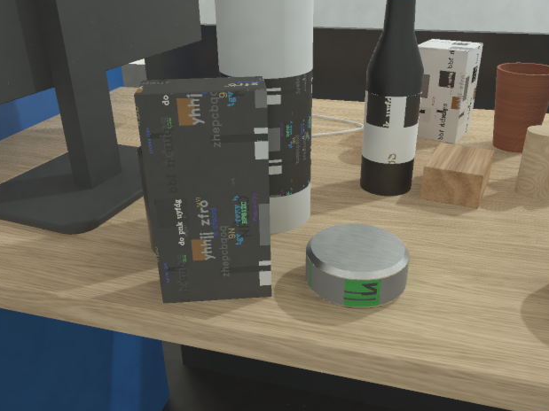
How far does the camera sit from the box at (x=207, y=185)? Roughly 38.1 centimetres.
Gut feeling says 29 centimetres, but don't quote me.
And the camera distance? About 38.1 centimetres from the camera.
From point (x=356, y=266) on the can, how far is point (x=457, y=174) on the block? The distance is about 21.6 centimetres.
